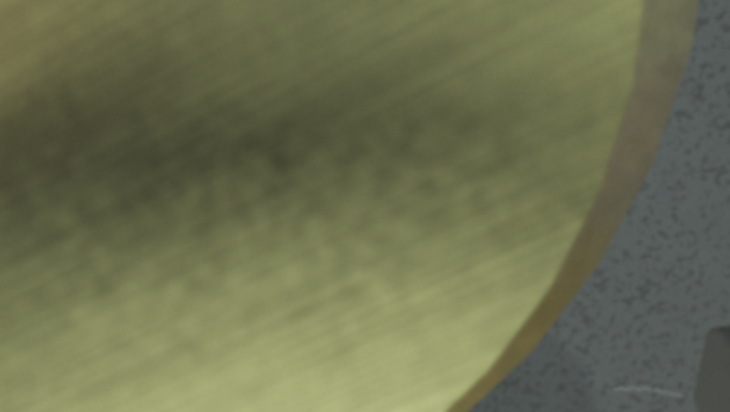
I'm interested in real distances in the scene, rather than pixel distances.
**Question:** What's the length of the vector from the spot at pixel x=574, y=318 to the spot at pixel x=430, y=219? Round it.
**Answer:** approximately 17 centimeters

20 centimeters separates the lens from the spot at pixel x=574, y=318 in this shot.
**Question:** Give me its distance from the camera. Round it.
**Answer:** 20 centimeters

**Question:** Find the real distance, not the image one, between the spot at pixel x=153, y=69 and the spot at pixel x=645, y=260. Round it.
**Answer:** approximately 17 centimeters

